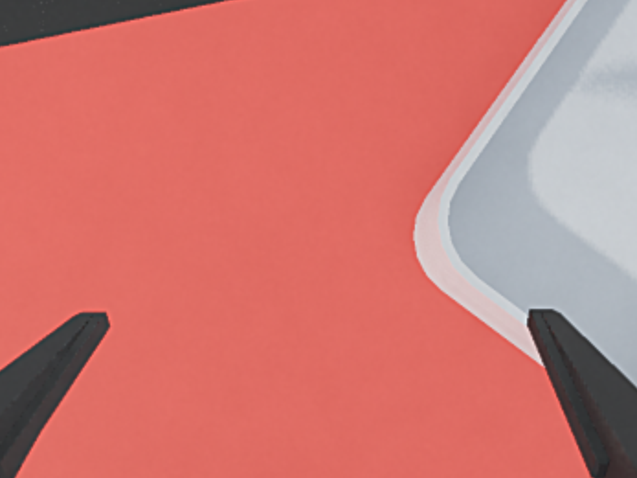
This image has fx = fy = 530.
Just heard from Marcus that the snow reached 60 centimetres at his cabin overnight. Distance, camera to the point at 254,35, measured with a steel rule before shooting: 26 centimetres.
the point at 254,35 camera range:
26 centimetres.
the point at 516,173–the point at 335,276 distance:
10.5 centimetres.
